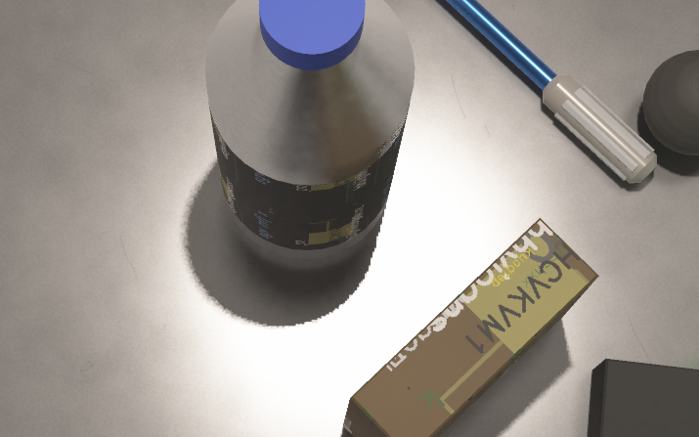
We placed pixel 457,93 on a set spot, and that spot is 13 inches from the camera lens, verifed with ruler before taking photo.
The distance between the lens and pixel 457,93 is 13 inches.
